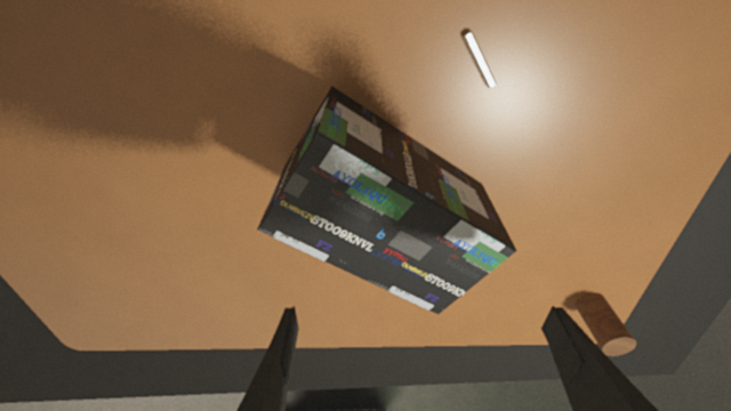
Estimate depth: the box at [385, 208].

157 millimetres

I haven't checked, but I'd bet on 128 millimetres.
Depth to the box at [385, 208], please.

157 millimetres

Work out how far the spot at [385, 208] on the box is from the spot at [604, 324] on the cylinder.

222 millimetres

